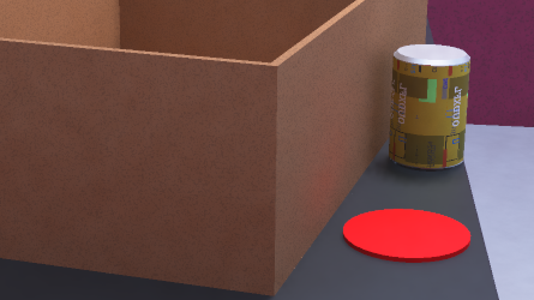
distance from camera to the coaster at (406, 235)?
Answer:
90.9cm
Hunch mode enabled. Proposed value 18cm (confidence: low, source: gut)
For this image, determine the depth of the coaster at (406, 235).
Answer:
90.9cm
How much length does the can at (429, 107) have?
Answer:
12.2cm
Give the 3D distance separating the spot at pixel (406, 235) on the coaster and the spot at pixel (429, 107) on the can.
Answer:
18.2cm
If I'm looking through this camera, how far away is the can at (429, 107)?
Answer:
105.1cm
